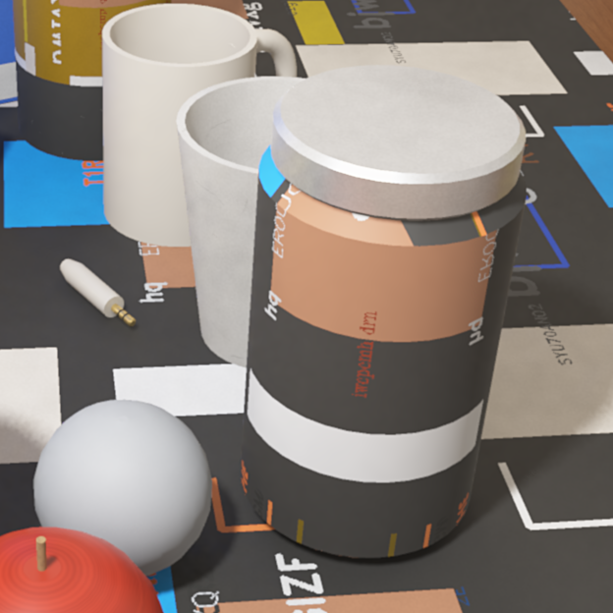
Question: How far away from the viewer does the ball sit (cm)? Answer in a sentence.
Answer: Seen from the camera, the ball lies at a depth of 42.2 cm.

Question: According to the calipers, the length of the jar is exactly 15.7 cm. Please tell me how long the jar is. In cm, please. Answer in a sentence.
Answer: The true length of the jar, not its pixel size, is 15.7 cm.

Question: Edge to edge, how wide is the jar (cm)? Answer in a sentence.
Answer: The physical width of the jar comes out to 7.7 cm.

